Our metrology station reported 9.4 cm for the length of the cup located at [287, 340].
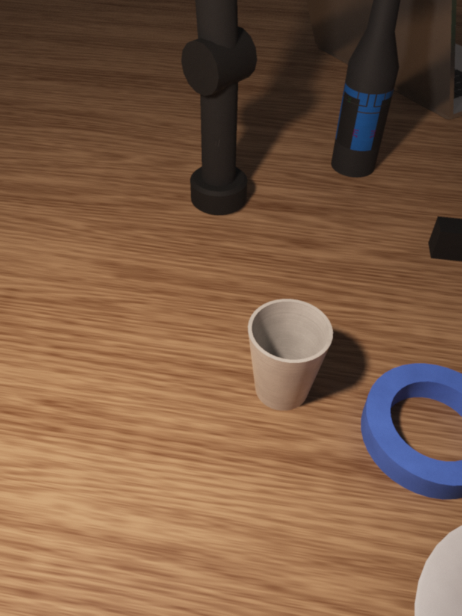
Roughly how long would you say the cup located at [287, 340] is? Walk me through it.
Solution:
Actual size = 9.4 cm (from the question)
No estimate is needed, so the answer is 9.4 cm.
